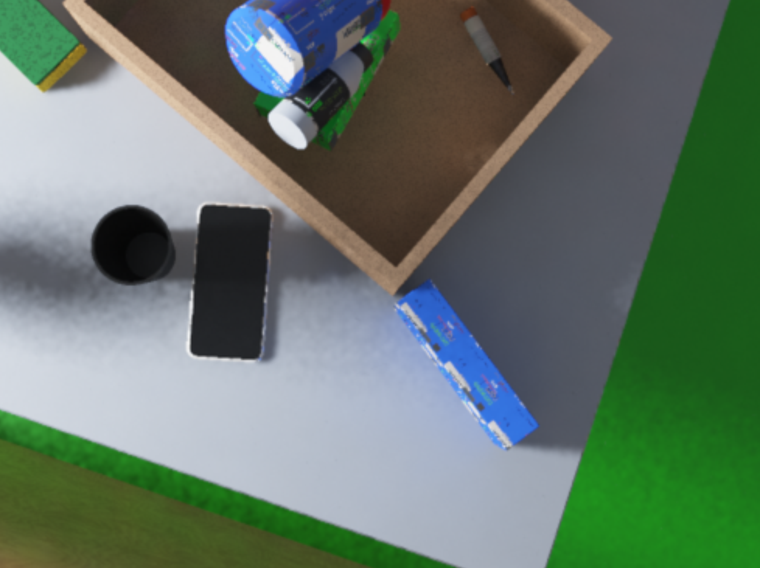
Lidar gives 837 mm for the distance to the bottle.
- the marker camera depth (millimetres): 922
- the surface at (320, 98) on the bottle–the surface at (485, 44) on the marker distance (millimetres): 154
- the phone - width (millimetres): 54
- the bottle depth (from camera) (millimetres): 837
